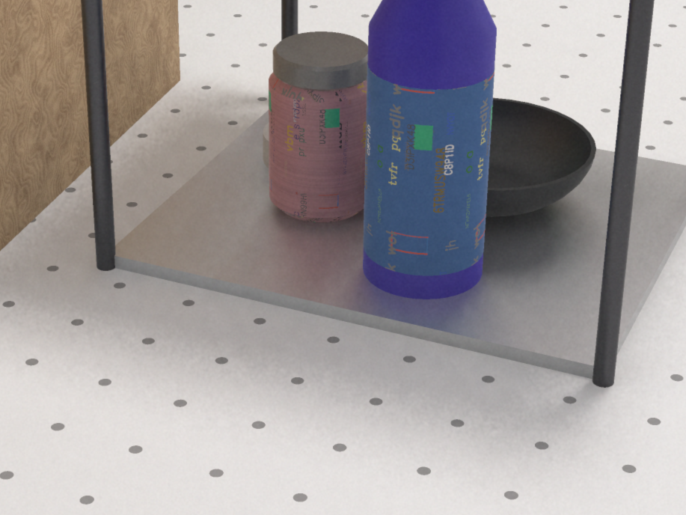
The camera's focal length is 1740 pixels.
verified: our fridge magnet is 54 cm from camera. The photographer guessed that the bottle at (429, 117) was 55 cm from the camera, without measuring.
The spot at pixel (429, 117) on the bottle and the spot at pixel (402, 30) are 5 cm apart.
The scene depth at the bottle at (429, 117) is 91 cm.
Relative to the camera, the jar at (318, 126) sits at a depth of 100 cm.
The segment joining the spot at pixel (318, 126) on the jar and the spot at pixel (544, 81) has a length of 30 cm.
